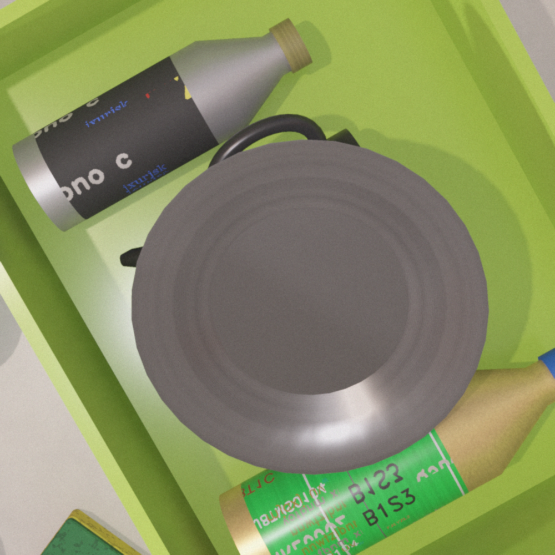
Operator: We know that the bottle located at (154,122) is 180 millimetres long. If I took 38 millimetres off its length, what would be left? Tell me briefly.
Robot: That would be 142 millimetres.
